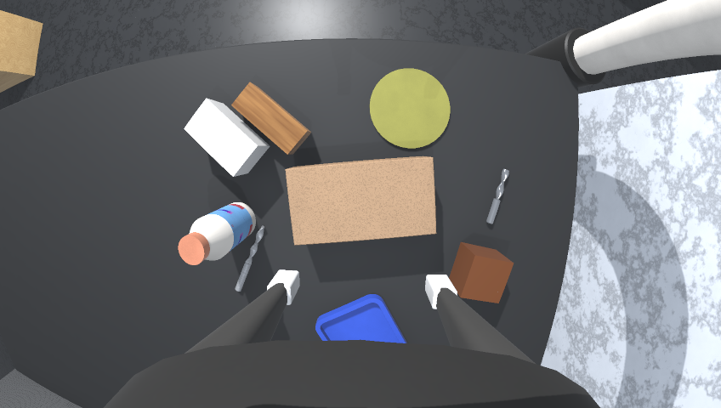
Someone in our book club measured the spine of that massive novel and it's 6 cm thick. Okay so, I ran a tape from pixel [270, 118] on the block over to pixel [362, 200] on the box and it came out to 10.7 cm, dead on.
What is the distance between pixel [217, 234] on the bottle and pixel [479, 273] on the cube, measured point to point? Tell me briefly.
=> Straight line: 22.5 cm.
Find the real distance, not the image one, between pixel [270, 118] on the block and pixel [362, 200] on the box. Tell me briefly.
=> You said it's 10.7 cm.
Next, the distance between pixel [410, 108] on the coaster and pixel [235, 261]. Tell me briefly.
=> 23.2 cm
